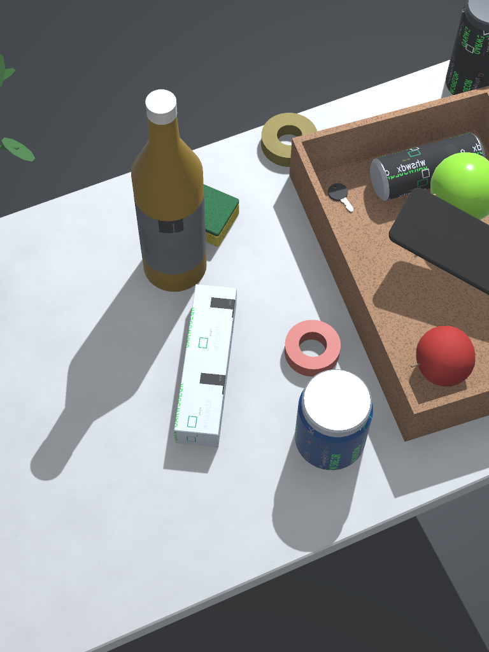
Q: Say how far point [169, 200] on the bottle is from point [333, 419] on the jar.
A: 0.282 m
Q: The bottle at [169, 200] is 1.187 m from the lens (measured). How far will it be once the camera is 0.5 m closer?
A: 0.687 m
